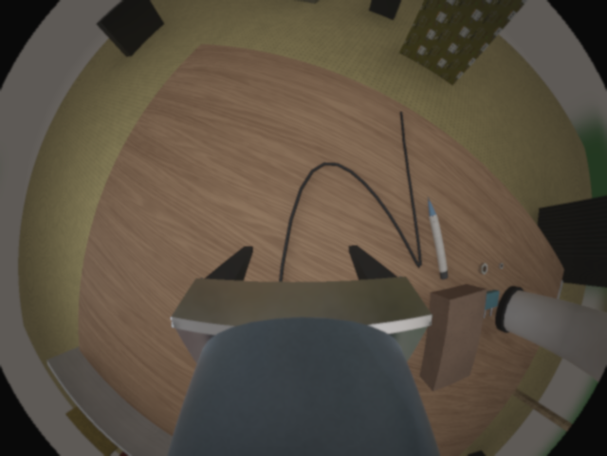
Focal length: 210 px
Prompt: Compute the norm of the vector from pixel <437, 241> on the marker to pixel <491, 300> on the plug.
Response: Roughly 163 mm

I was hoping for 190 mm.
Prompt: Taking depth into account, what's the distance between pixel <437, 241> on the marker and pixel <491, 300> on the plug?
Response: Roughly 163 mm

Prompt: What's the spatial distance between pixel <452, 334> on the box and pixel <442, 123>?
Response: Roughly 1345 mm

